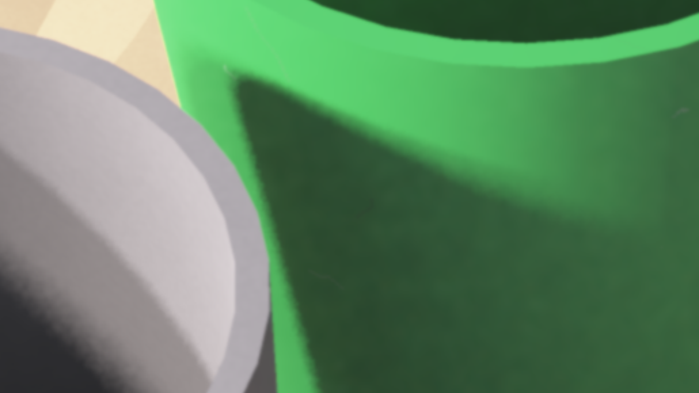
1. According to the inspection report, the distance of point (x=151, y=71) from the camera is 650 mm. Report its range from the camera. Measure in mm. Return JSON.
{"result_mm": 650}
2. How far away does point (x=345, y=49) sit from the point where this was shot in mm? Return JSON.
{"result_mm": 500}
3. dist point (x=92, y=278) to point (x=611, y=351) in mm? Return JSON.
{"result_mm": 56}
